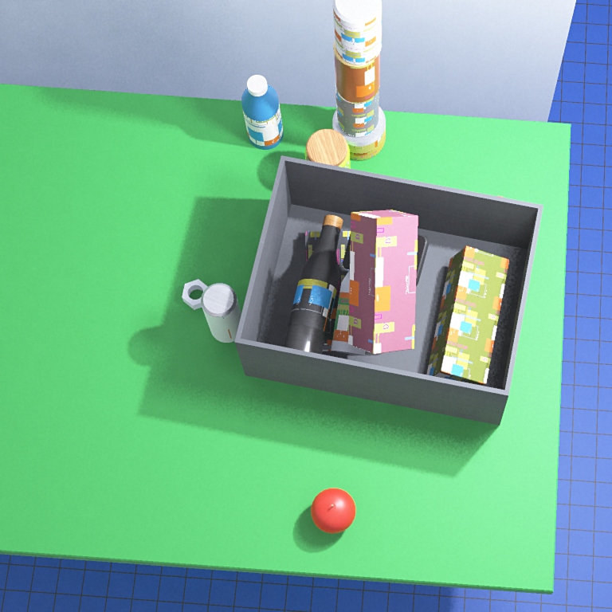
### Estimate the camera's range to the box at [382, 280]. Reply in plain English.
Somewhere near 6.8ft.

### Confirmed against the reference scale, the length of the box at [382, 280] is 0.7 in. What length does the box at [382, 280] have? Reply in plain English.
I think there's been a mix-up: it looks like 0.7ft, not 0.7 in.

